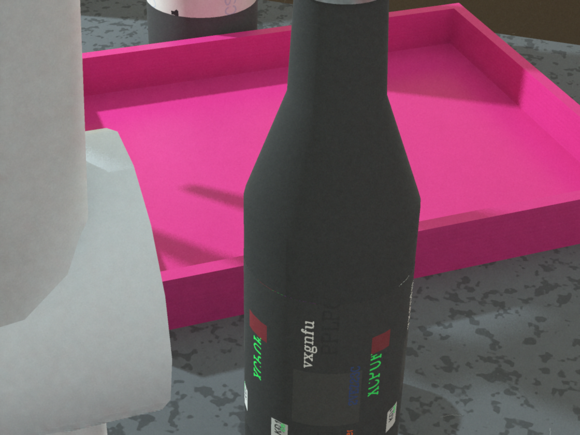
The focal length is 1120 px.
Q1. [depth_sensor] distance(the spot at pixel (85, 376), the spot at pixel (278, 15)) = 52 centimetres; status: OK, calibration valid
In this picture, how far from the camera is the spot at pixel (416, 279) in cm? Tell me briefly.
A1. That's 48.2 centimetres.

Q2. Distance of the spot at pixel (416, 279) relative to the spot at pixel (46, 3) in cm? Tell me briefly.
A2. It comes to 33.9 centimetres.

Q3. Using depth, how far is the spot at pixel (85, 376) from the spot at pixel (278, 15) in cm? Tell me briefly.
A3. It comes to 52 centimetres.

